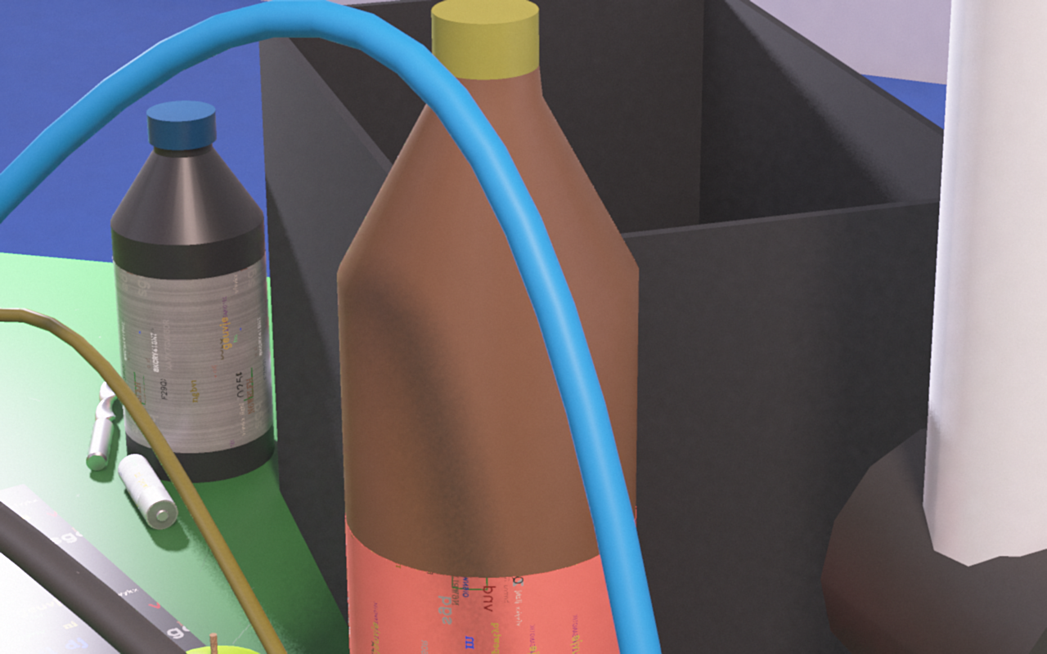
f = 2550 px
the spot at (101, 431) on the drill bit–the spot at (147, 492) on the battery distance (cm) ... 8
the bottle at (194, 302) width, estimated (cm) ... 7
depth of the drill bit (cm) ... 118
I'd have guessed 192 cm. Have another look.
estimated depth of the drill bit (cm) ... 118
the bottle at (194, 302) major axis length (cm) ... 17
